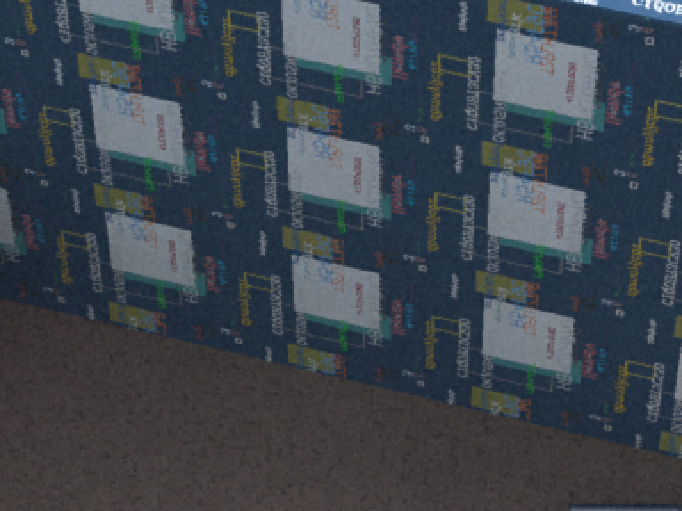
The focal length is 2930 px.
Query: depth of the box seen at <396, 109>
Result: 793 millimetres.
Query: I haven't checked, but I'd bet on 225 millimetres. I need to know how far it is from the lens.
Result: 793 millimetres.
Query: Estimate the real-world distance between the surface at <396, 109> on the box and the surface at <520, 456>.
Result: 141 millimetres.
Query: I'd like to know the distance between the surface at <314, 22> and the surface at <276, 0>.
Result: 11 millimetres.
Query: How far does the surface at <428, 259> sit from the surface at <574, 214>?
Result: 54 millimetres.
